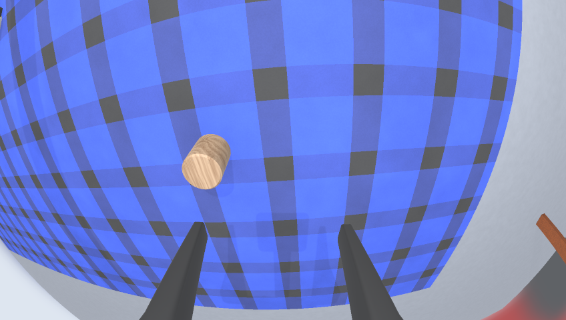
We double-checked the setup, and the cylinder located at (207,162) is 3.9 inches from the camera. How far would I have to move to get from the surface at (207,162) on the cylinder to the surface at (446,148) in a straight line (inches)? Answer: 5.2
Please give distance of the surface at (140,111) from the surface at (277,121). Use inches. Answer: 2.9
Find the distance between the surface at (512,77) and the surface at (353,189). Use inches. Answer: 5.1
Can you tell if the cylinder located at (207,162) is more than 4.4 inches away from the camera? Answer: Nope
